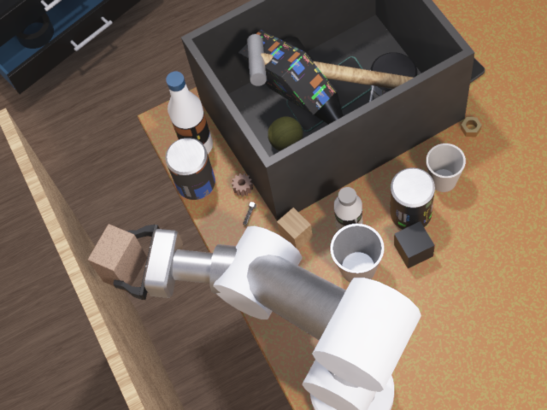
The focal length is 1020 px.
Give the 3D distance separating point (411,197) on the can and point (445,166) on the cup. 0.16 meters
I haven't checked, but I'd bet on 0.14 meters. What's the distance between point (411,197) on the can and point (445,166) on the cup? 0.16 meters
